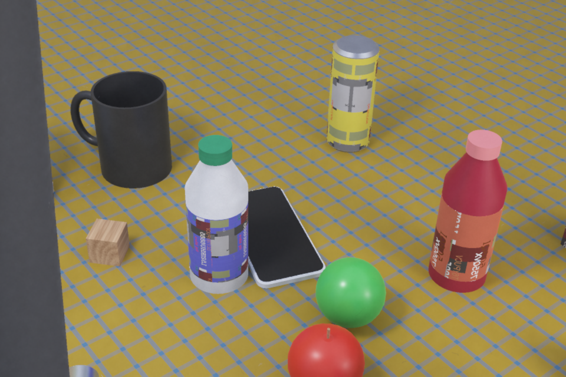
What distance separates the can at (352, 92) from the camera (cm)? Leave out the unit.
93.4
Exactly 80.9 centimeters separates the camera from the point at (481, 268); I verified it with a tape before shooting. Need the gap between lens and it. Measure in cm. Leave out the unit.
80.9
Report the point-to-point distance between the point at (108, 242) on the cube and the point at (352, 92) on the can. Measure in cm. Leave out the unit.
33.7
